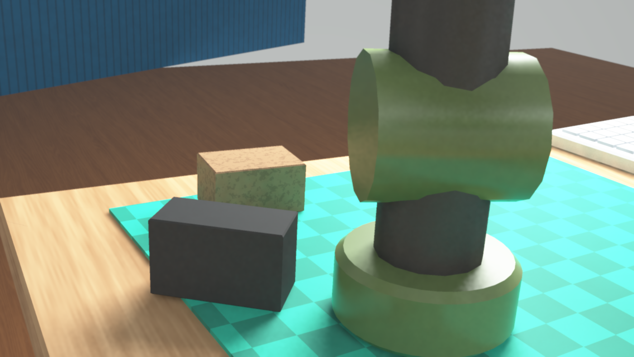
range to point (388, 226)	34.1 centimetres.
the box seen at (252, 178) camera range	46.7 centimetres.
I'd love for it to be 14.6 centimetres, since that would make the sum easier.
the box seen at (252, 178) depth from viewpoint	46.7 centimetres.
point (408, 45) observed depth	31.2 centimetres.
